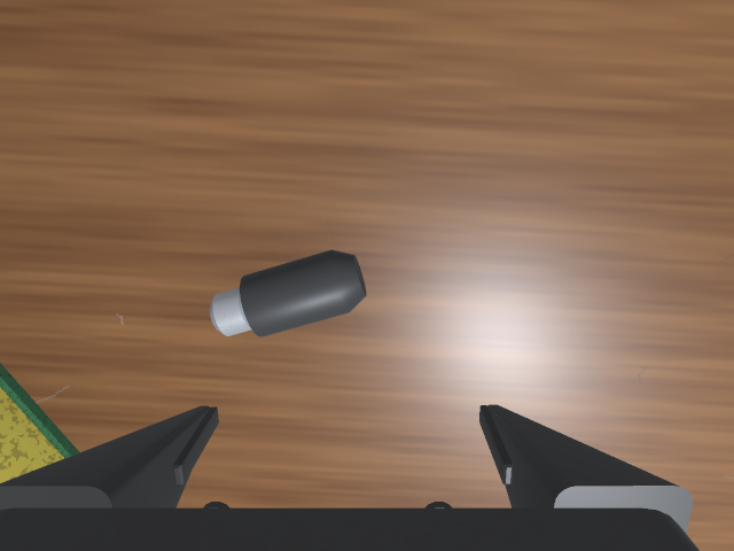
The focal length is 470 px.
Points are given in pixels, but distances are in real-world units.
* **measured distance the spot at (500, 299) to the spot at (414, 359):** 4 centimeters
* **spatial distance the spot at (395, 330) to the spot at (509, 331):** 4.4 centimeters
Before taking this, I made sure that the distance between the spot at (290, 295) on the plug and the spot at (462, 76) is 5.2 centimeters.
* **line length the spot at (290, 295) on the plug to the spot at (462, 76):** 5.2 centimeters
